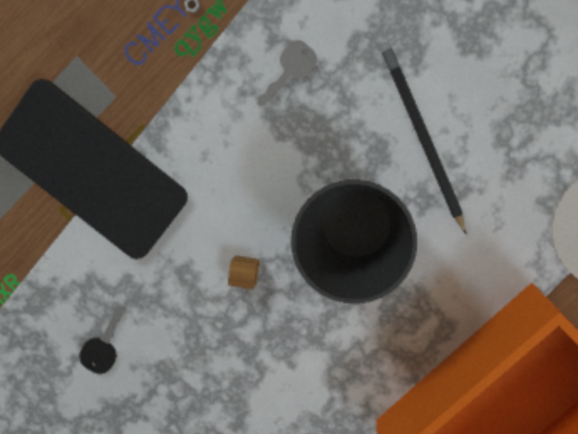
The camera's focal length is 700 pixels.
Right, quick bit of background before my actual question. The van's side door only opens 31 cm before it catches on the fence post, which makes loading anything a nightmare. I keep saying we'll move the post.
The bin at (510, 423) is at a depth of 53 cm.
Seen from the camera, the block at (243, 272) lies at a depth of 52 cm.
